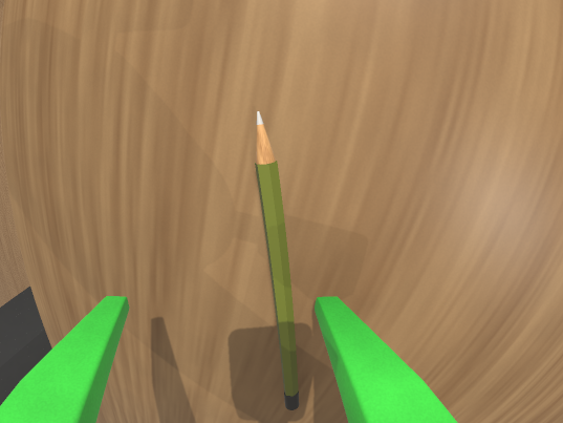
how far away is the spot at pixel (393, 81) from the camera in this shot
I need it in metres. roughly 0.082 metres
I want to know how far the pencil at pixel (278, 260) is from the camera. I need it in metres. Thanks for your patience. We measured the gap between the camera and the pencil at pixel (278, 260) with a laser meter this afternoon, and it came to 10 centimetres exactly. 0.1 metres
